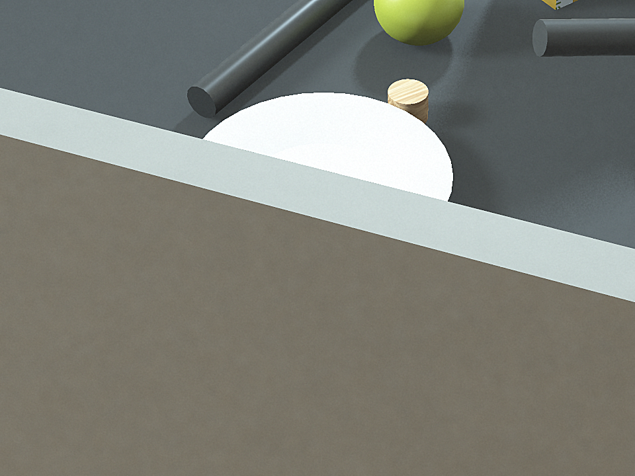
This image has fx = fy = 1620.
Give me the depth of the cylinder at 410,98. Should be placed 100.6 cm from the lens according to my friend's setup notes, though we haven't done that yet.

106.6 cm.

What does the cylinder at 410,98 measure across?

2.9 cm.

